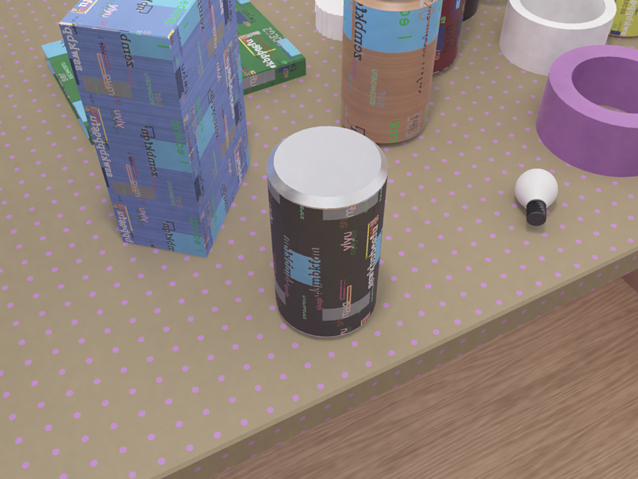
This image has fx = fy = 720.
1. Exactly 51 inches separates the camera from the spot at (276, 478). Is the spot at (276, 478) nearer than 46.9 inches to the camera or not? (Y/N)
N.
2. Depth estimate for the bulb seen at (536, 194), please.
23.1 inches.
